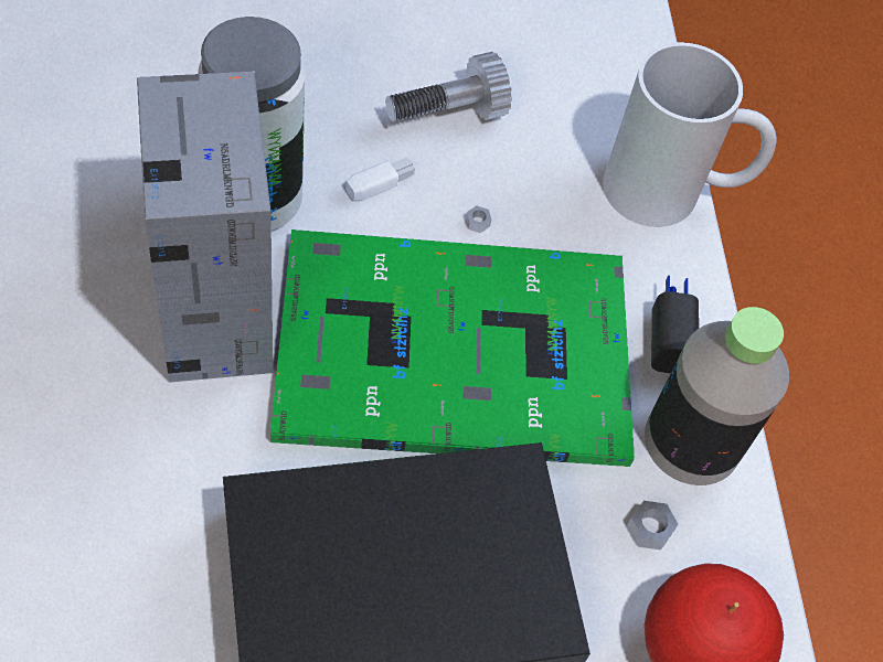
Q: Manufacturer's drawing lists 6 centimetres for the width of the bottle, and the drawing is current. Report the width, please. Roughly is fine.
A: That's given as 6 centimetres.
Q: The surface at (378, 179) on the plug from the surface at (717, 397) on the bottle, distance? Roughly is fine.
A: It comes to 29 centimetres.
